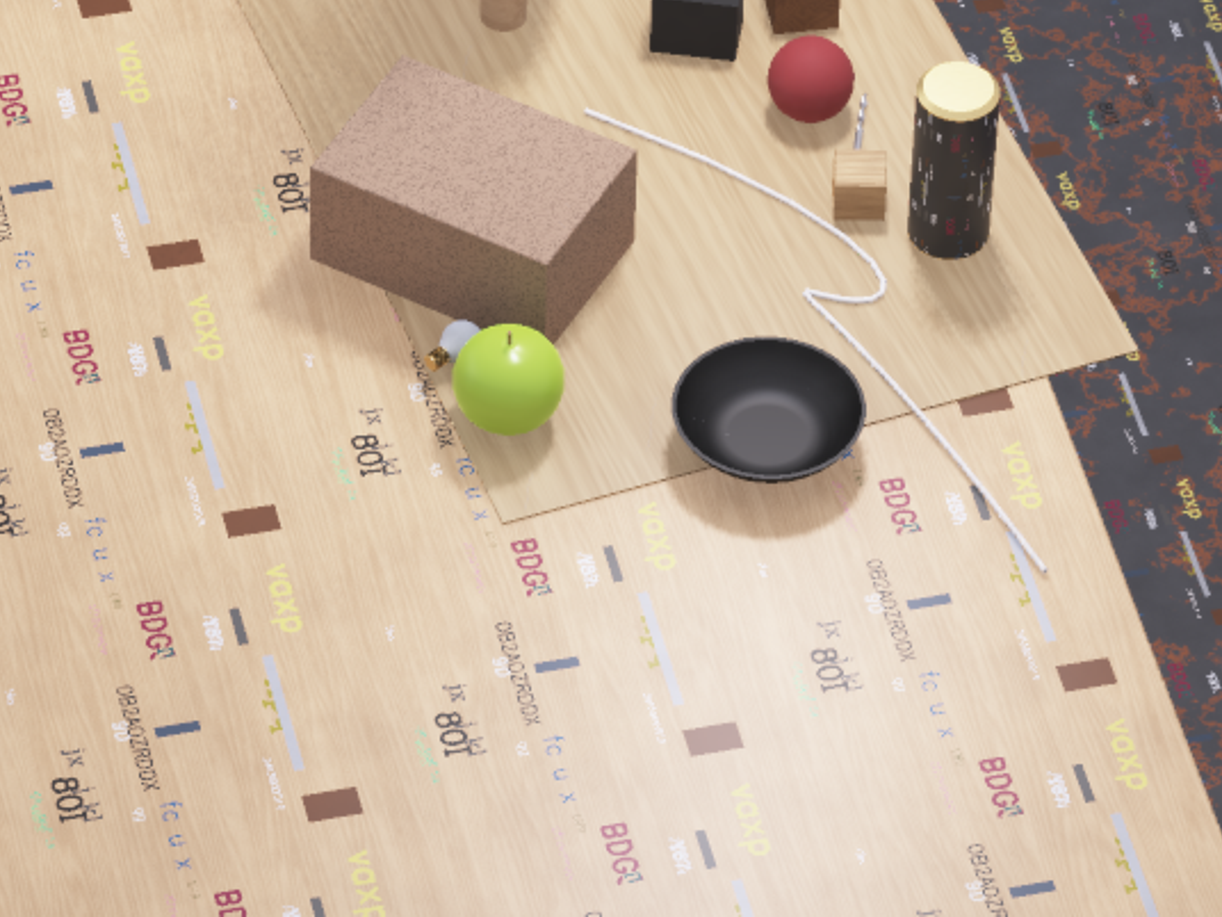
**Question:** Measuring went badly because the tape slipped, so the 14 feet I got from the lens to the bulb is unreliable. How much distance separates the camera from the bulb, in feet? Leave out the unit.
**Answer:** 17

